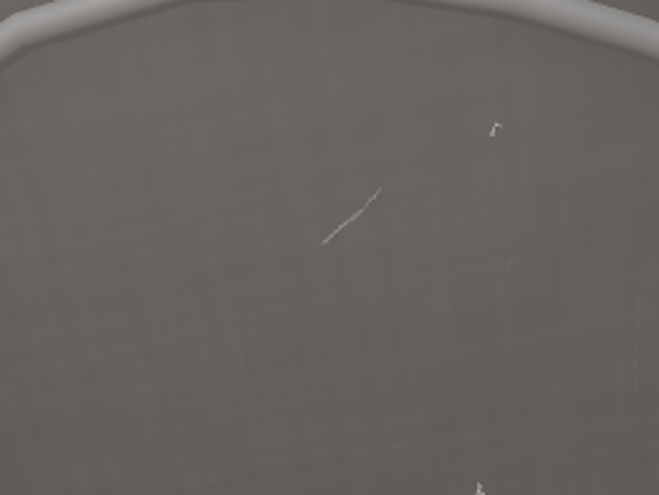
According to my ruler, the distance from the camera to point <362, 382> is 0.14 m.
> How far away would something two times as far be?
0.28 m.
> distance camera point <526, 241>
0.135 m.
